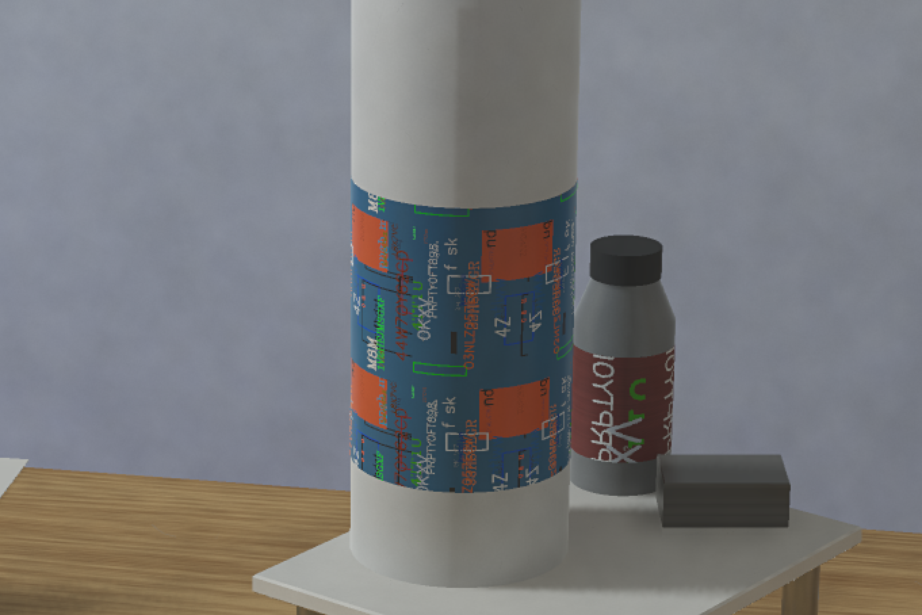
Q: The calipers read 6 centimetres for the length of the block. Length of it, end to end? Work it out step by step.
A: Real size ≈ 6.0 cm (given)
Answer: 6.0 cm
